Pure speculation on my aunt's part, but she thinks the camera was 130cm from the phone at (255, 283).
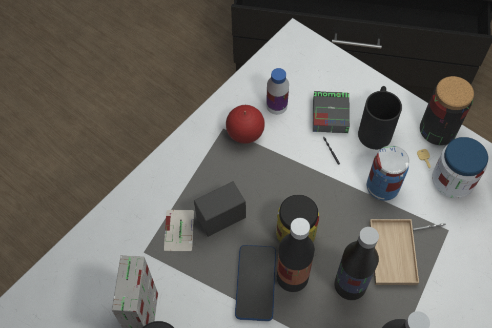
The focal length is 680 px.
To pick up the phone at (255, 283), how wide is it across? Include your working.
Depth ≈ 126.4 cm
Endpoints: (237, 281), (274, 284)
Span in pixels = √((274 − 237)² + (284 − 281)²) = 37 px
Real span = depth × span in pixels / focal length = 126.4 × 37 / 680 = 6.9 cm
